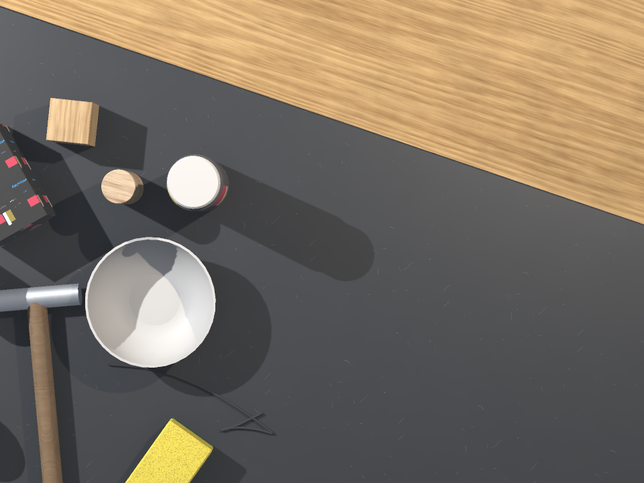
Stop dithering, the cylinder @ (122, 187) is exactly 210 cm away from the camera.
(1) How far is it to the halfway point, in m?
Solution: It works out to 1.05 meters.
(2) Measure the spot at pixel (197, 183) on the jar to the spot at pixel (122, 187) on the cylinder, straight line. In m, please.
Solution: I get 0.14 meters.
